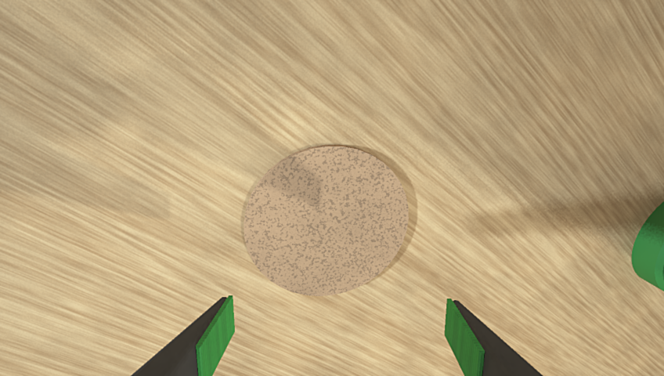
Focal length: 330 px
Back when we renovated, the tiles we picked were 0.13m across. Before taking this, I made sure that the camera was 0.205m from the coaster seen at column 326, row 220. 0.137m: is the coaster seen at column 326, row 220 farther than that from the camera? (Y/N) Y
